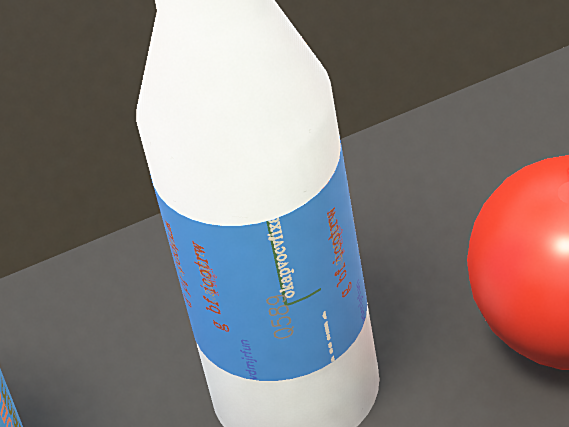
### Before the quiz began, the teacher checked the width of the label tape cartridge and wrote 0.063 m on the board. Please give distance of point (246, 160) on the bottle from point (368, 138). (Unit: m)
0.207 m

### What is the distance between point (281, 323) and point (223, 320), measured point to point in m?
0.019 m

